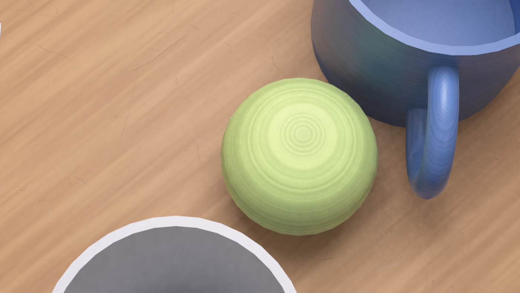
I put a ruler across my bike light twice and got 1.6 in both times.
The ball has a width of 2 in.
